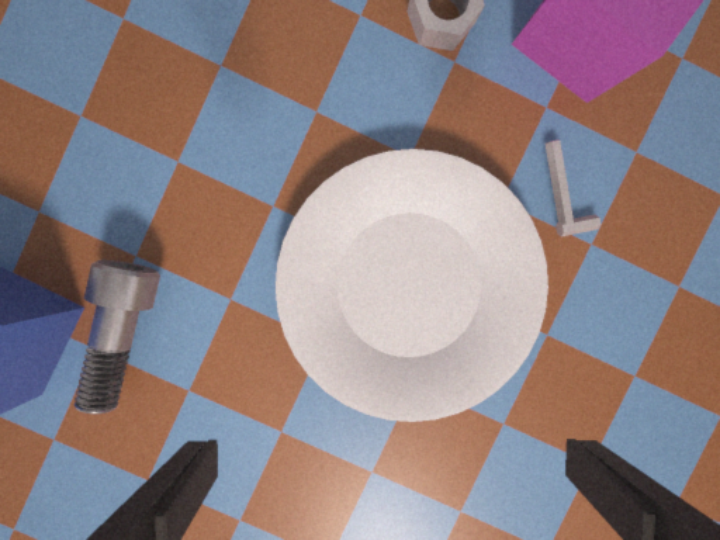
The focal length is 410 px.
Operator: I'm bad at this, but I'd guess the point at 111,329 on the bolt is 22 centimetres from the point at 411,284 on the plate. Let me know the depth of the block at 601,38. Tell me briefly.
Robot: Roughly 18.3 centimetres.
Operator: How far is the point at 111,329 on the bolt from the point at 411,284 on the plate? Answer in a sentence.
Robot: That's roughly 15.2 centimetres.
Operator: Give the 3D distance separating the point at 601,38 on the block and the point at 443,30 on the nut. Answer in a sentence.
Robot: They're about 7.1 centimetres apart.
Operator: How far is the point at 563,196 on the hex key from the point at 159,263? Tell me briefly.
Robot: Around 22.1 centimetres, point to point.
